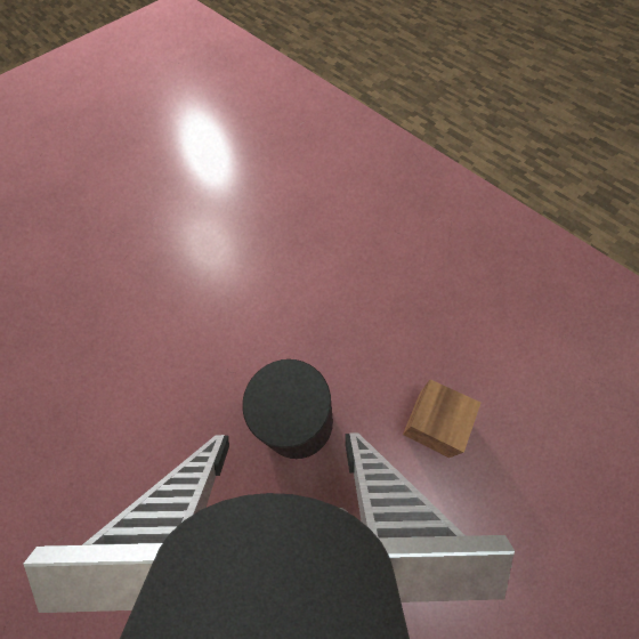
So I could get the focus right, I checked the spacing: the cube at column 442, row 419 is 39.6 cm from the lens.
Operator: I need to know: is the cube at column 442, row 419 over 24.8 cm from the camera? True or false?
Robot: true
